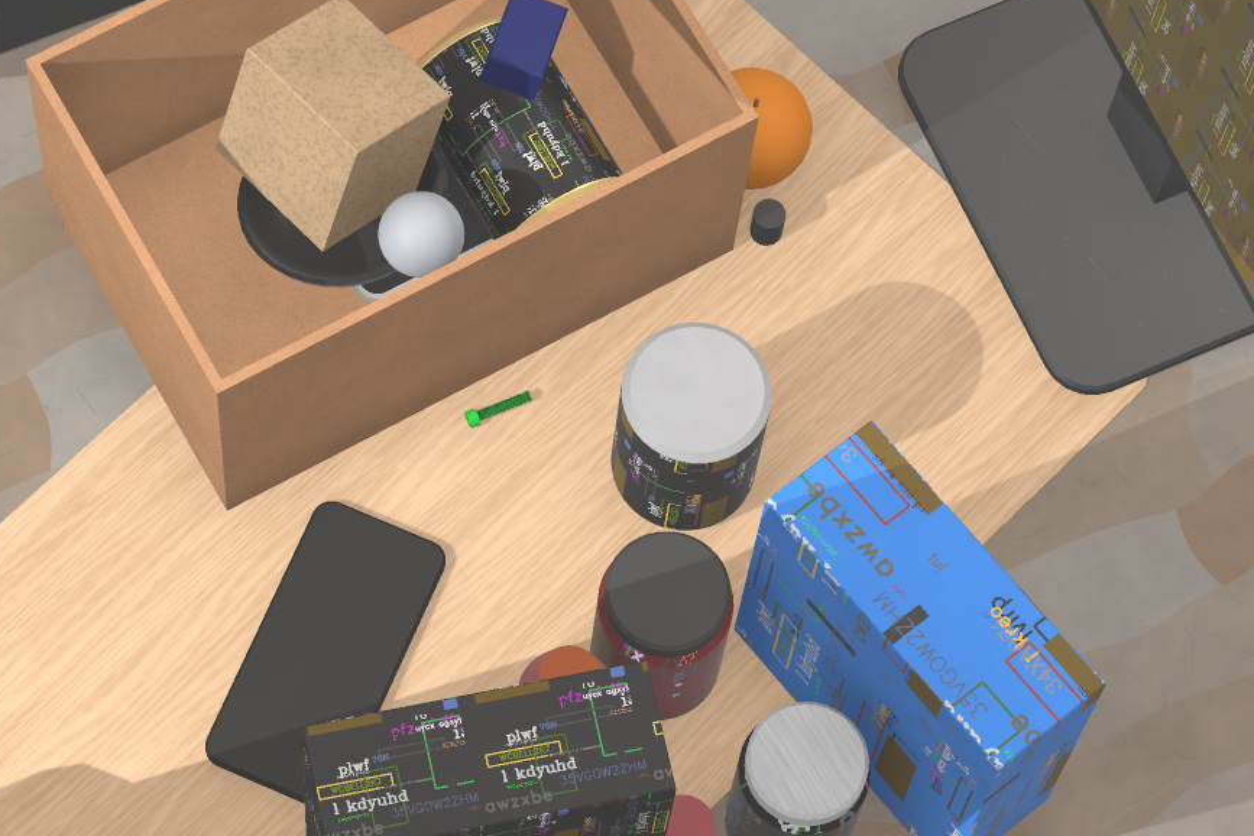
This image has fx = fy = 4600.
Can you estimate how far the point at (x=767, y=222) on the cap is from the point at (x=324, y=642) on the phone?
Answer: 0.32 m
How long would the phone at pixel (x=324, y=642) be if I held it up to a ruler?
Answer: 0.15 m
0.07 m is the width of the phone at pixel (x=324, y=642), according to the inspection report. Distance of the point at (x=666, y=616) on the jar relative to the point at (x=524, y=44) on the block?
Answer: 0.3 m
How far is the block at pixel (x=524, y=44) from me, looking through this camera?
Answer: 2.22 m
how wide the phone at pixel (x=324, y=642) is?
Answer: 0.07 m
